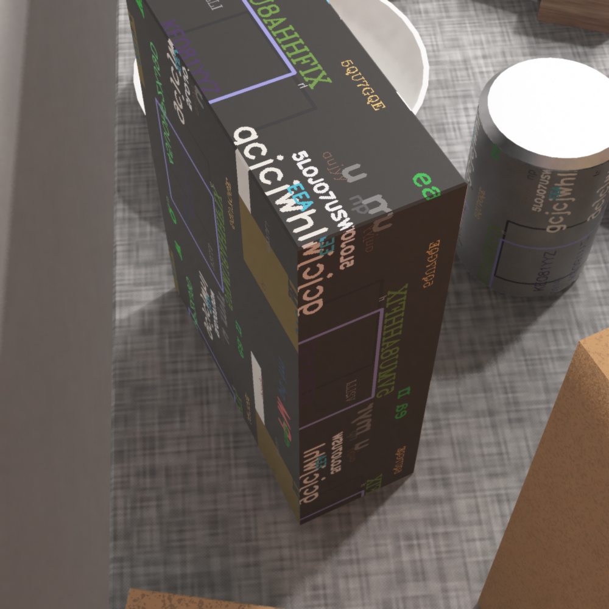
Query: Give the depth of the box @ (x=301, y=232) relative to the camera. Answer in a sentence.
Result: The depth is 33.6 cm.
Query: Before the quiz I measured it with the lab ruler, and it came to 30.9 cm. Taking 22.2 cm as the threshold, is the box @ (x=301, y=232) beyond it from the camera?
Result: yes
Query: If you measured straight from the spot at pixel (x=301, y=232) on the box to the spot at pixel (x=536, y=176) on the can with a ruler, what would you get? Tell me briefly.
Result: Straight line: 18.5 cm.
